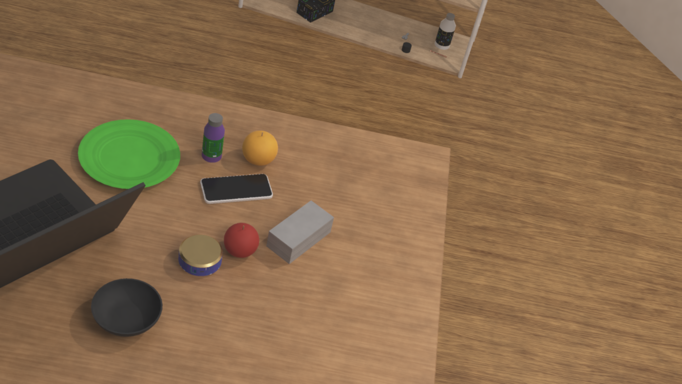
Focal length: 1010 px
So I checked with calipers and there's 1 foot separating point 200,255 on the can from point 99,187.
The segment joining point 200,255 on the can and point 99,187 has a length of 1 foot.
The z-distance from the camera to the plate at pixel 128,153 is 7 feet.
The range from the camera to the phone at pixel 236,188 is 7 feet.
